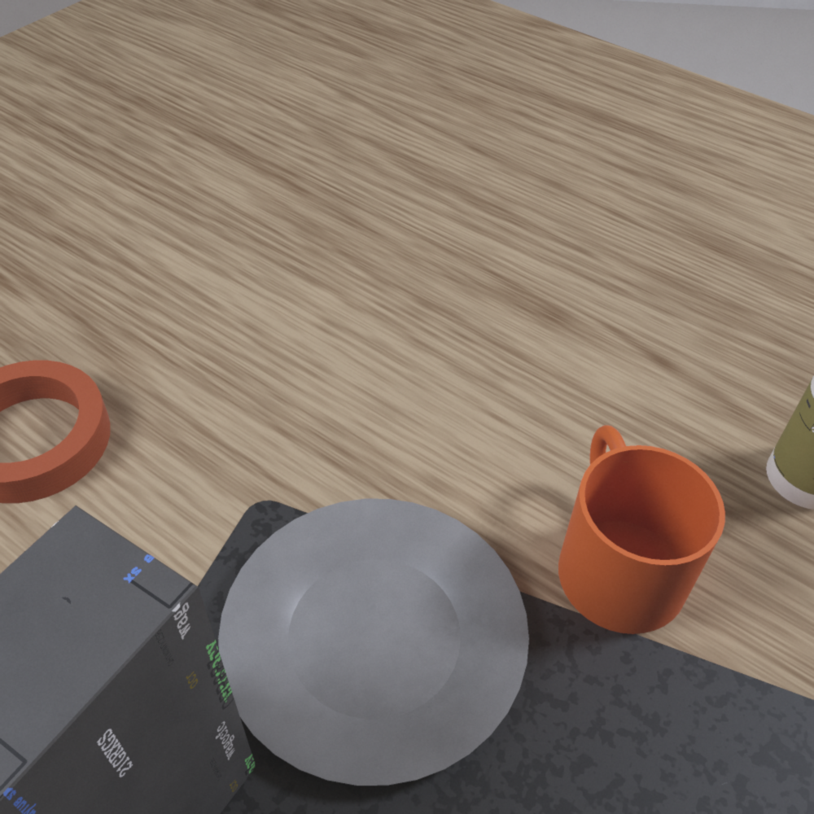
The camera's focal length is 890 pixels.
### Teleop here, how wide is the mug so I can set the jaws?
7.6 cm

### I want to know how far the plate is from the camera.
52.2 cm

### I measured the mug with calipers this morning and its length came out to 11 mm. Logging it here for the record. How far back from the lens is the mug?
57.4 cm

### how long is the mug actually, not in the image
11 mm can't be right. It looks like about 11.2 cm.

